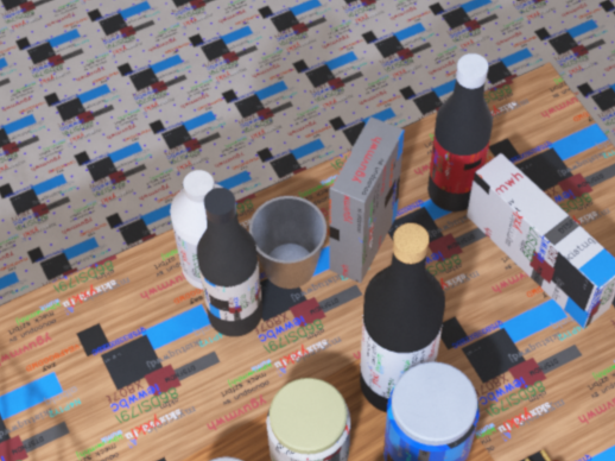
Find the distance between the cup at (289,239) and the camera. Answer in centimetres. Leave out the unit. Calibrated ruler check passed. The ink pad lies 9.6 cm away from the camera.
144.9
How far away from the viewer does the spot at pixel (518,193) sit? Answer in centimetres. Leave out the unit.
138
